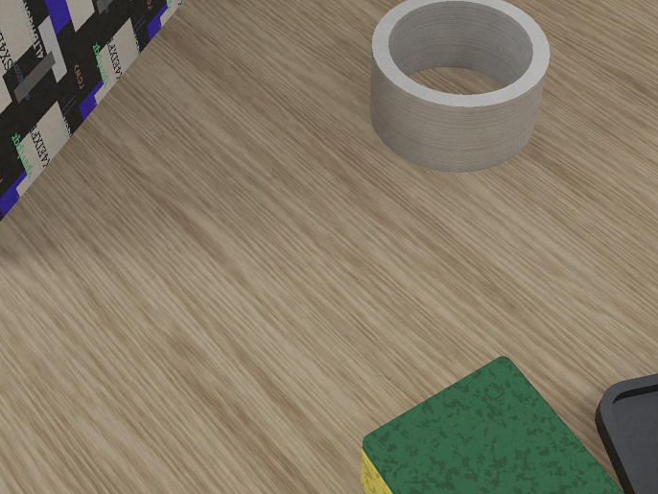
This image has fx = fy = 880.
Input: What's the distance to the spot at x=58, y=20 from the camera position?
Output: 444 mm
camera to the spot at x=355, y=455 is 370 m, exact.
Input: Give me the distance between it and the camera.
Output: 370 m can't be right. It looks like about 372 mm.
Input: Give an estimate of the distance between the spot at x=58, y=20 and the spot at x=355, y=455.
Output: 260 mm
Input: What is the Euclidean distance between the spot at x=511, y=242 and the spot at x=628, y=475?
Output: 130 mm
